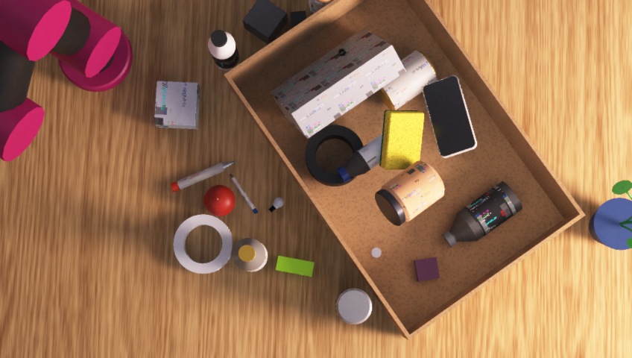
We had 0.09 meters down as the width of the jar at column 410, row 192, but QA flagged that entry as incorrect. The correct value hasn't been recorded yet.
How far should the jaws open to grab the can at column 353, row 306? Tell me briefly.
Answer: 0.07 meters wide.
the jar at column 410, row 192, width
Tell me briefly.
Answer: Probably around 0.08 meters.
